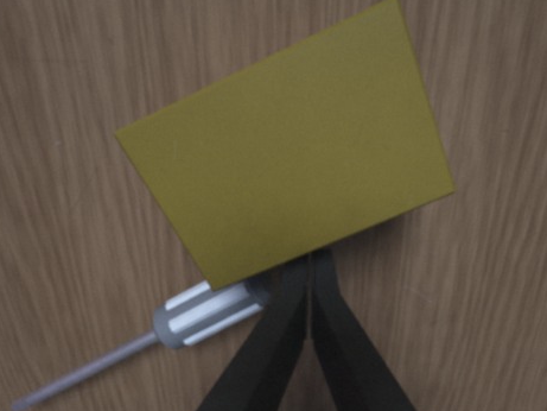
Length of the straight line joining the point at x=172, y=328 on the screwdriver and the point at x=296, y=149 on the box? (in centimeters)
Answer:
9.8
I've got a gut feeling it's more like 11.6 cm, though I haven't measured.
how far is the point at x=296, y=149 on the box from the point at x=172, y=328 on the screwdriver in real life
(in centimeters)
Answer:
9.8
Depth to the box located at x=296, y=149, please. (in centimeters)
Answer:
10.8
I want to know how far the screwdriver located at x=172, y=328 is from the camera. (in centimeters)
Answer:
16.6
